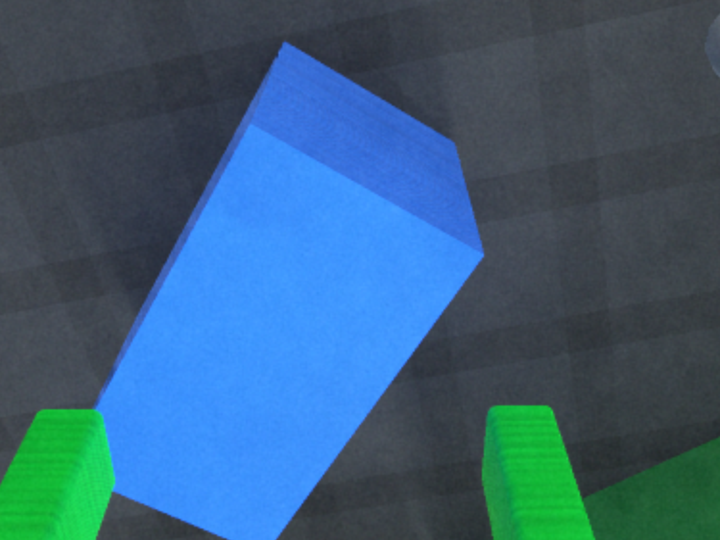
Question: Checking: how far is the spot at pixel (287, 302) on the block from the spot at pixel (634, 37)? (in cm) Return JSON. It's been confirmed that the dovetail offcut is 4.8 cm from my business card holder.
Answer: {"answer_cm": 10.5}

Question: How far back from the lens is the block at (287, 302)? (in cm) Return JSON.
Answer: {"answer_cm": 15.8}

